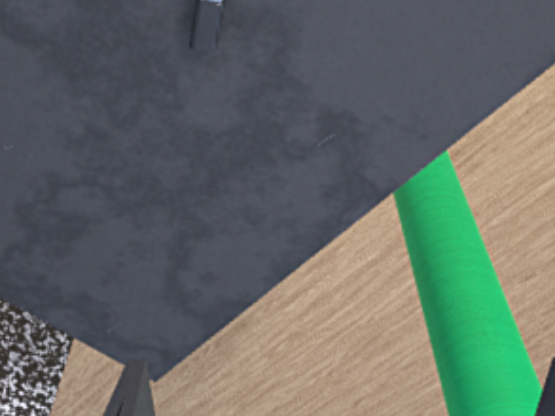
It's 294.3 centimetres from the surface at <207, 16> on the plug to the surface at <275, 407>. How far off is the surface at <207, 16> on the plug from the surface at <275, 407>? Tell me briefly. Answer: No need to estimate: it's 294.3 centimetres.
